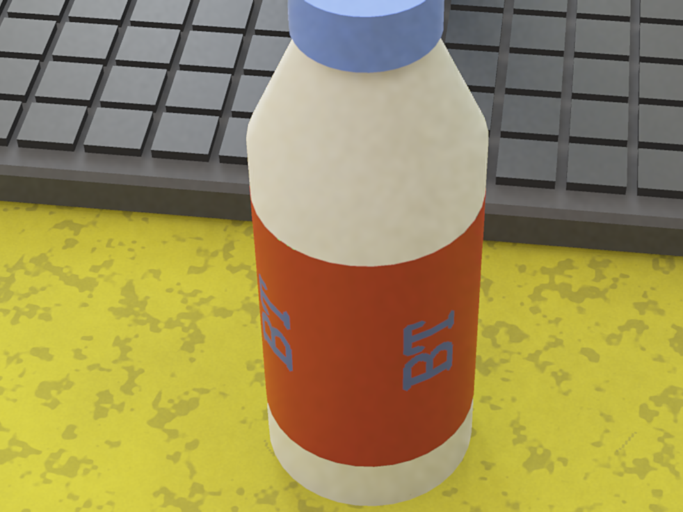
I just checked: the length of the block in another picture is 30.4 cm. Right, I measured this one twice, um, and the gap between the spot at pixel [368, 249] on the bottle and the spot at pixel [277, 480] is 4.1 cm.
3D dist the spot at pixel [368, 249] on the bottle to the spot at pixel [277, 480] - 4.1 cm
